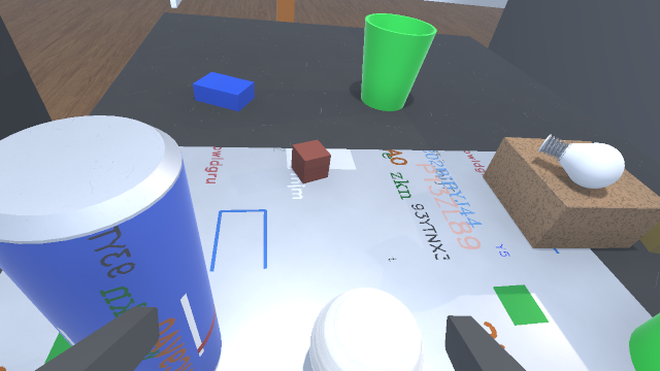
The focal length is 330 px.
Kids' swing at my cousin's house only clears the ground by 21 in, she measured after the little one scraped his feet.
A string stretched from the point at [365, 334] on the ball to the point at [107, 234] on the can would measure 4 in.
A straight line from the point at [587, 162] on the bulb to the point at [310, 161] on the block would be 8 in long.
